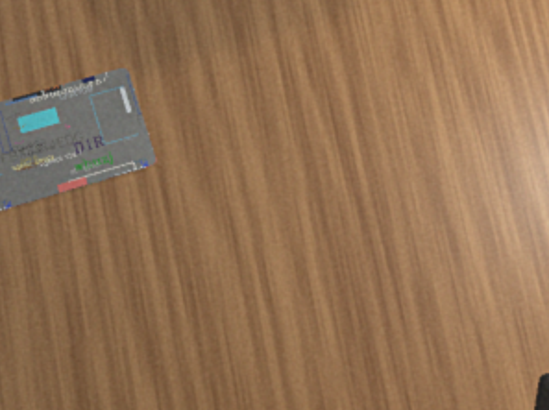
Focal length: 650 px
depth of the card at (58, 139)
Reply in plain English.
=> The camera is 13 inches from the card at (58, 139).
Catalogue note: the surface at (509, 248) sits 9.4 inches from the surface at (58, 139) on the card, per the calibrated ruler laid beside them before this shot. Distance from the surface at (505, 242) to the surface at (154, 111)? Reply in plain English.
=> Straight line: 7.7 inches.
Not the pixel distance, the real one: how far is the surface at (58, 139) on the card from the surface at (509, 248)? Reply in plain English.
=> Straight line: 9.4 inches.
